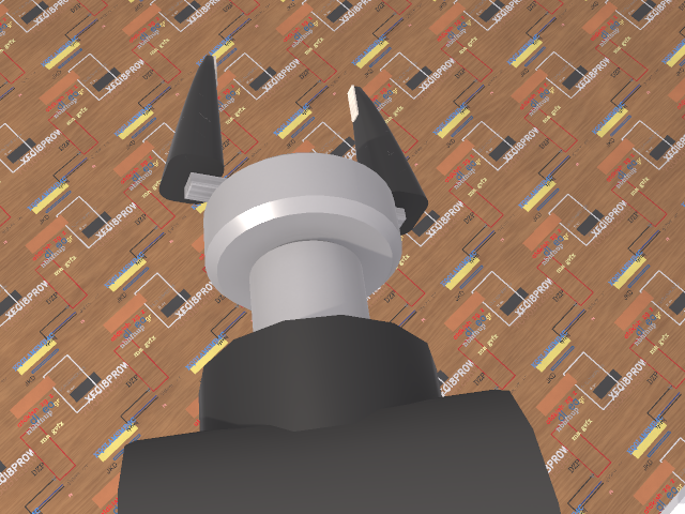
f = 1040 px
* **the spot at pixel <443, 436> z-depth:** 0.282 meters
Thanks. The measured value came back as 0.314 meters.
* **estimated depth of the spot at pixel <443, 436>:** 0.314 meters
